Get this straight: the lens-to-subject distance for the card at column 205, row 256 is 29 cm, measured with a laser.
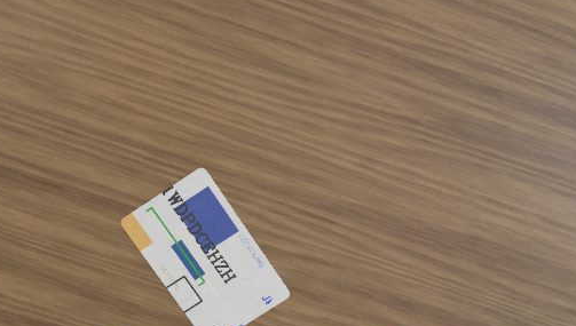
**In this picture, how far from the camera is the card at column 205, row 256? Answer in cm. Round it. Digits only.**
29

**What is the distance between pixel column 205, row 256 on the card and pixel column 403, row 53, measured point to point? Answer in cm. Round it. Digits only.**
15

